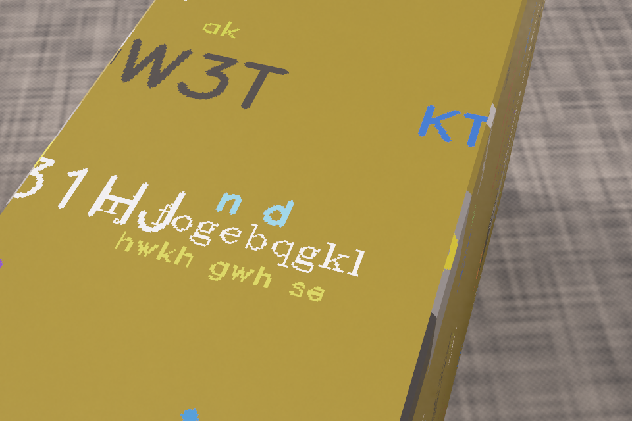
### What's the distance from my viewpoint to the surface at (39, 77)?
Approximately 43.4 cm.

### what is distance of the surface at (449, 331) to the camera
Approximately 16.4 cm.

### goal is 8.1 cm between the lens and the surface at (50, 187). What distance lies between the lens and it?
Approximately 12.4 cm.

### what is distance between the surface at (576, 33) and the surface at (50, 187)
Approximately 37.9 cm.

